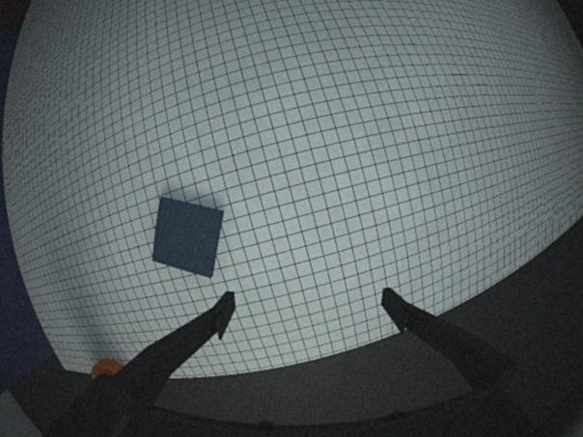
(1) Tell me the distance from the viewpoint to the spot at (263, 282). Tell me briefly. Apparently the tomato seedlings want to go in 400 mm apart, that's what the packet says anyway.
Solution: The camera is separated from the spot at (263, 282) by 222 mm.
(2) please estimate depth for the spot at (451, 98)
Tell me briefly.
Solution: The distance between the lens and the spot at (451, 98) is 208 mm.
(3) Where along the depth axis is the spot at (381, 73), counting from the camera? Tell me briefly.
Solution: The distance from the camera to the spot at (381, 73) is 204 mm.
